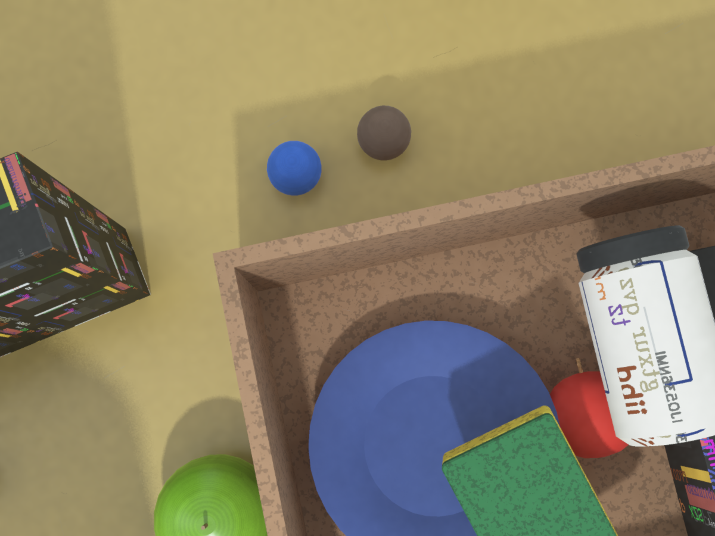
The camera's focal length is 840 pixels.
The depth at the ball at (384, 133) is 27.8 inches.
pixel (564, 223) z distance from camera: 28.6 inches
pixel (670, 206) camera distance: 29.1 inches
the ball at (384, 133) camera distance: 27.8 inches
